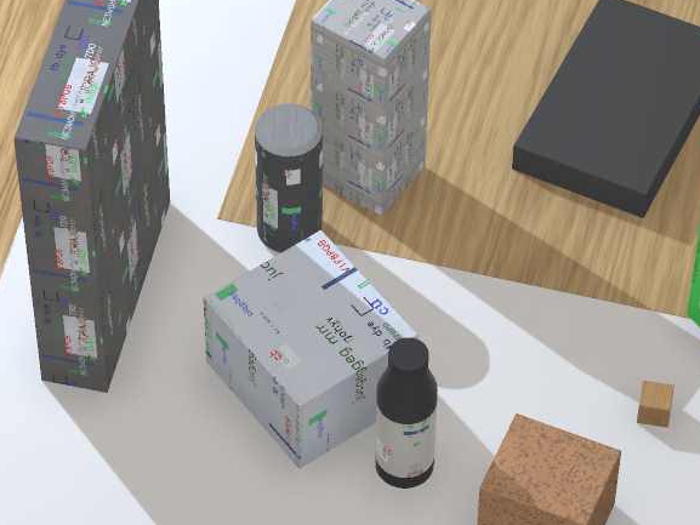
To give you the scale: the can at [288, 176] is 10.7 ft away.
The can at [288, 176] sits 10.7 ft from the camera.
